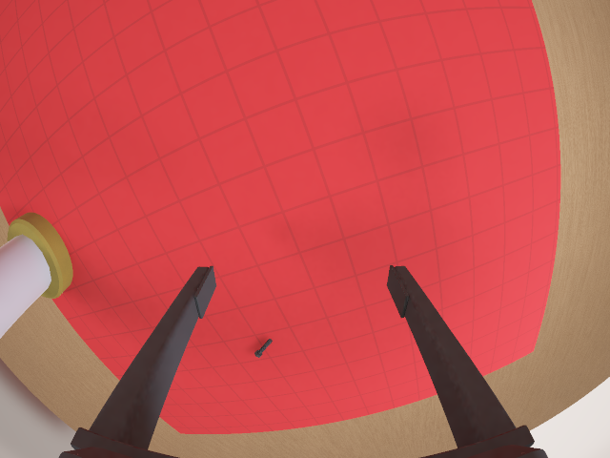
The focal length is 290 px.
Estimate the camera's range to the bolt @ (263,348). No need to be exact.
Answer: 0.24 m.
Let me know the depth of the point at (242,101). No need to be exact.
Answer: 0.16 m.
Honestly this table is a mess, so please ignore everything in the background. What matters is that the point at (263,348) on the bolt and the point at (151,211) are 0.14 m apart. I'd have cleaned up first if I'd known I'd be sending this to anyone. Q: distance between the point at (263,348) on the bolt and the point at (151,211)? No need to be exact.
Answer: 0.14 m.
